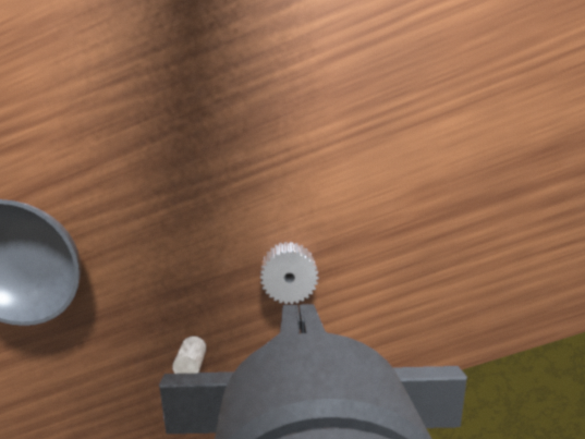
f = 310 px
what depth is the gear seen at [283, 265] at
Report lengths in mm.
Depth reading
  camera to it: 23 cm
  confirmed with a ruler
230 millimetres
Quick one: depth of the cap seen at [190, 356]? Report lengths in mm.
239 millimetres
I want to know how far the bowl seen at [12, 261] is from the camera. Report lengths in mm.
233 millimetres
